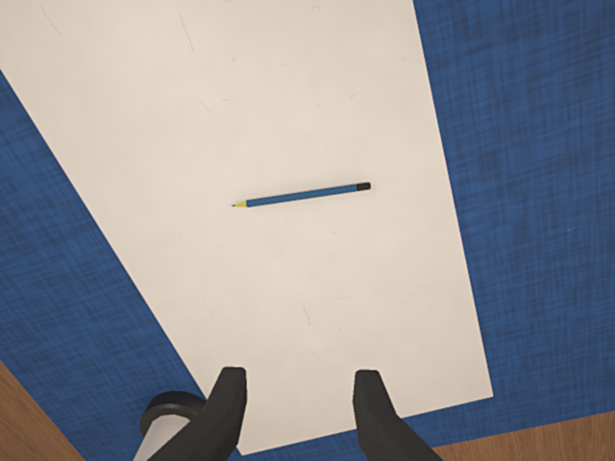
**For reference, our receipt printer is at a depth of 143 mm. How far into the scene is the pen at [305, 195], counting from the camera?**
310 mm.

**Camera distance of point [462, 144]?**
The depth is 301 mm.

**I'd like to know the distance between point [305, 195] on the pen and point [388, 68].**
Roughly 129 mm.

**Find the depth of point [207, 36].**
I'd estimate 270 mm.

